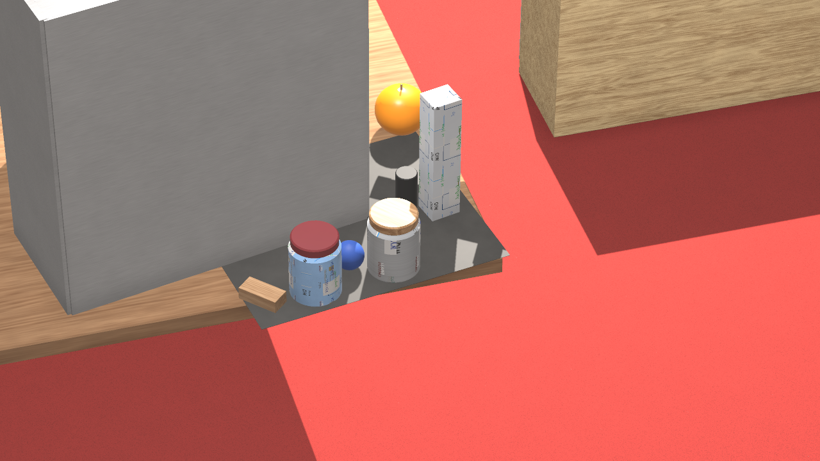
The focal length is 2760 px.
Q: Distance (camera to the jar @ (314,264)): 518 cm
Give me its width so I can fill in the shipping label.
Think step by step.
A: Depth ~ 518.0 cm (given)
Edges: (288, 263), (341, 263)
Size in the image = 341 - 288 = 53 px
Real size = depth * size in the image / focal length = 518.0 * 53 / 2760 = 9.9 cm
